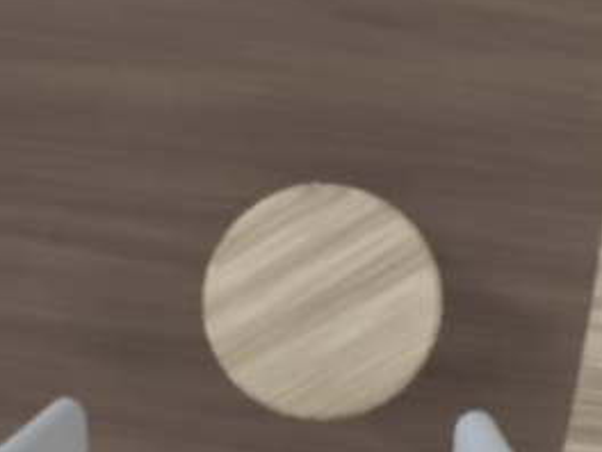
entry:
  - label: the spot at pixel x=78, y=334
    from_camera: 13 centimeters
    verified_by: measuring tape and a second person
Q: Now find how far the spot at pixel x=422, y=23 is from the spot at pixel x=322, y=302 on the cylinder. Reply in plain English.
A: Going straight from the spot at pixel x=322, y=302 on the cylinder to the spot at pixel x=422, y=23 covers 5.7 centimeters.
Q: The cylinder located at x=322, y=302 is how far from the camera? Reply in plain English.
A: Seen from the camera, the cylinder located at x=322, y=302 lies at a depth of 10 centimeters.
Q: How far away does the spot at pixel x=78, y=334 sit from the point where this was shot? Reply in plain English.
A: The spot at pixel x=78, y=334 sits 13 centimeters from the camera.
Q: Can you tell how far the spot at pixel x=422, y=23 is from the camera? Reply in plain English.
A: The spot at pixel x=422, y=23 has a depth from the camera of 12.7 centimeters.
